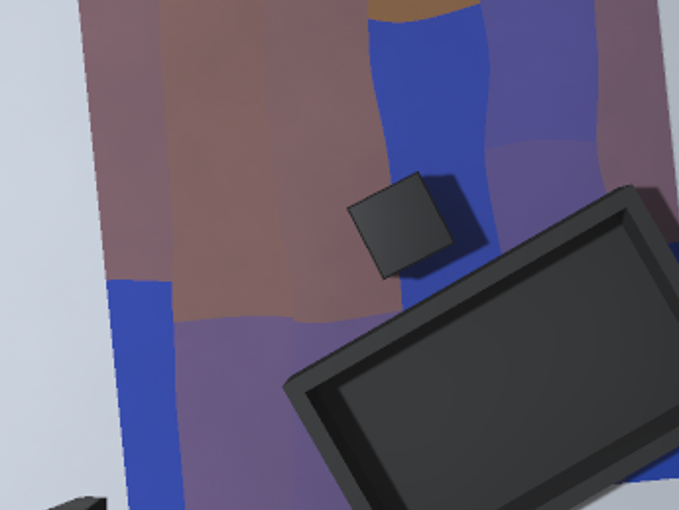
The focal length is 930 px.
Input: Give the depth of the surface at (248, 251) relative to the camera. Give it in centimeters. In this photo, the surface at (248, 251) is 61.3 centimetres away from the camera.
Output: 61.3 cm
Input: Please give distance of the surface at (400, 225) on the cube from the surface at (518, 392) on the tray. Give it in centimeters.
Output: 13.9 cm
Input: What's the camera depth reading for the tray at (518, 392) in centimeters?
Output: 59.5 cm
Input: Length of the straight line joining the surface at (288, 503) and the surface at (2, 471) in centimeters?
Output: 18.7 cm
